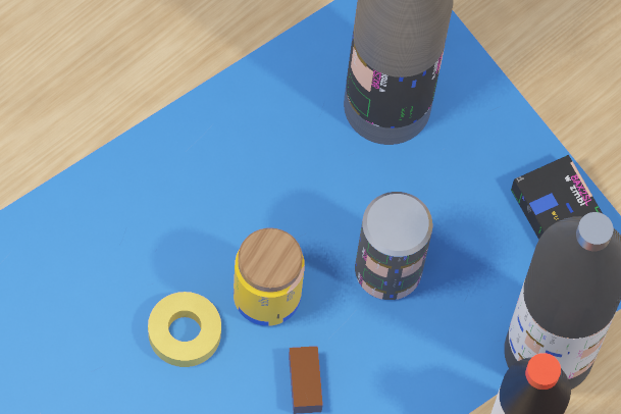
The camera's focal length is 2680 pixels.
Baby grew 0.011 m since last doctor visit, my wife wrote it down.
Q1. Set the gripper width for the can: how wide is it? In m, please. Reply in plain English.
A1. Around 0.06 m across.

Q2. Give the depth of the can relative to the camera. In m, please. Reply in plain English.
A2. Roughly 2.5 m.

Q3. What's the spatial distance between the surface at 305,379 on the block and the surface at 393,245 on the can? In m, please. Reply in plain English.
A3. I get 0.16 m.

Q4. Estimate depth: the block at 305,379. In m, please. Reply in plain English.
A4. That's 2.55 m.

